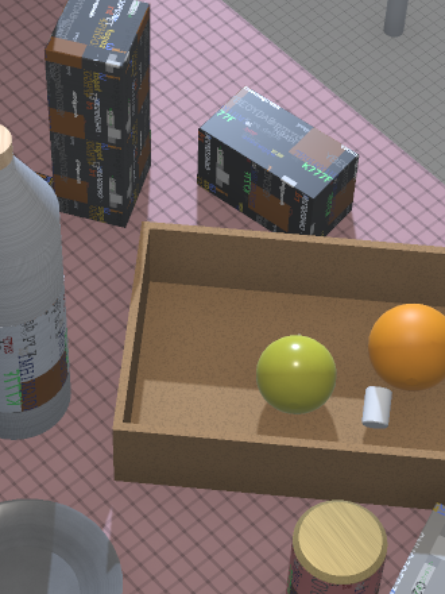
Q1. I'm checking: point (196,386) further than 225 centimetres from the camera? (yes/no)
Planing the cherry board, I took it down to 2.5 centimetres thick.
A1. No.

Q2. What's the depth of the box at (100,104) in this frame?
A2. About 150 centimetres.

